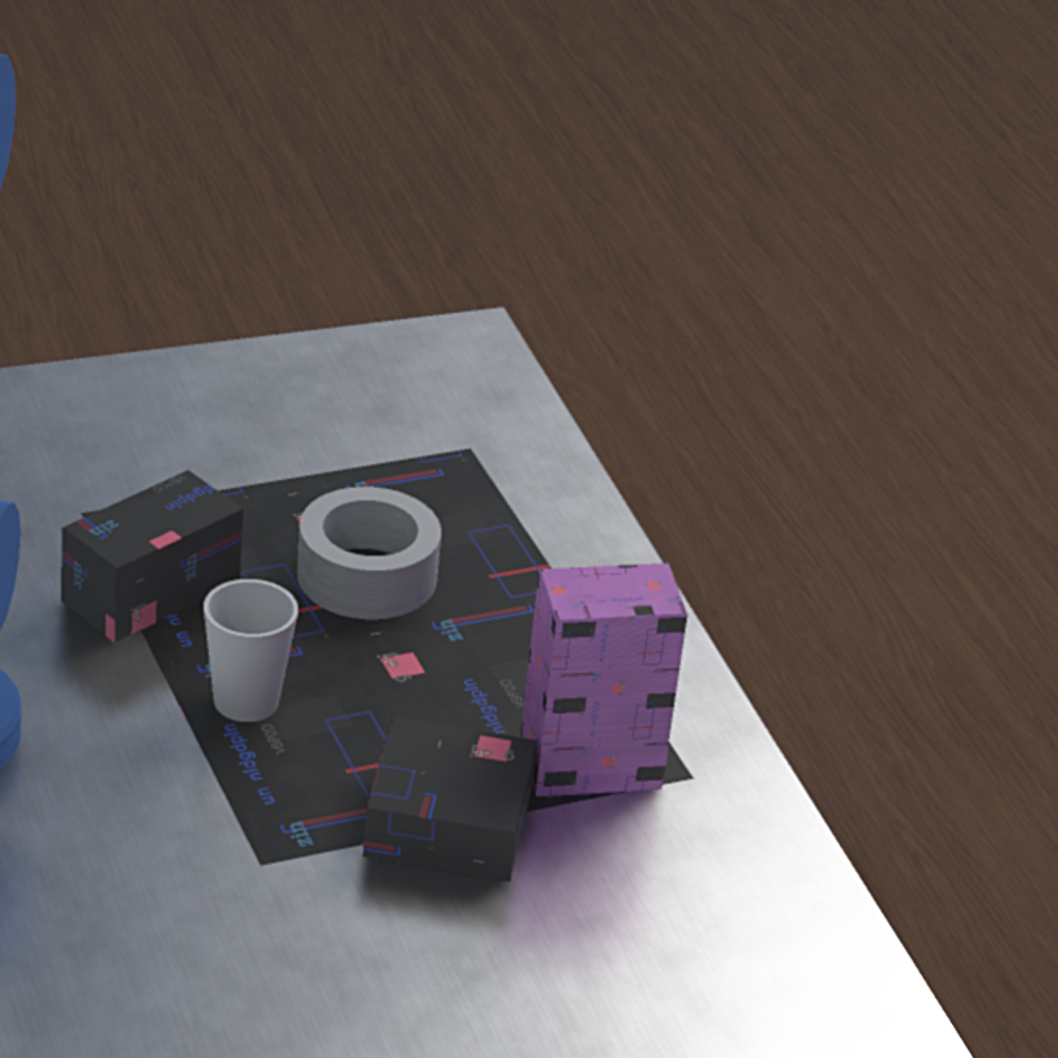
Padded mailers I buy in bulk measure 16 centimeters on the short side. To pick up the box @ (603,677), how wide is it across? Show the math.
Depth ≈ 247.9 cm
Edge pixels: (529, 671), (676, 687)
Size in pixels = √((676 − 529)² + (687 − 671)²) = 148 px
Focal length ≈ 3410 px
Physical size = depth × size in pixels / focal length = 247.9 × 148 / 3410 = 10.8 cm
